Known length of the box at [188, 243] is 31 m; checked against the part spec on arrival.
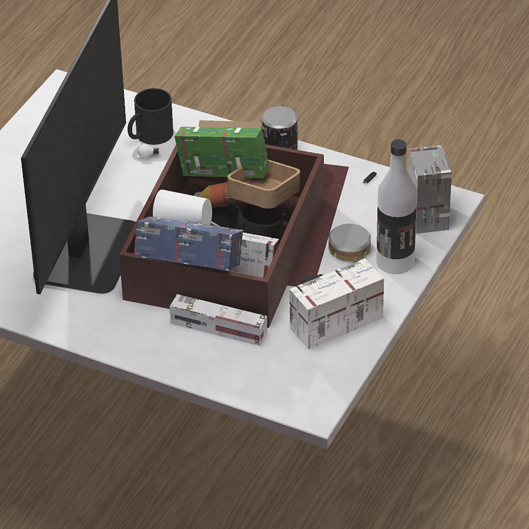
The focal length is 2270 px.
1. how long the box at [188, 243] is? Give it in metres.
It looks closer to 0.2 m, so I'd double-check that 31 m.
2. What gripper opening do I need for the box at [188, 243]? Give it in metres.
0.08 m
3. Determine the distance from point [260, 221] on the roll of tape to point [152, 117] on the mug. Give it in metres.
0.36 m
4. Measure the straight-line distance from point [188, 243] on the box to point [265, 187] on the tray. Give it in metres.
0.29 m
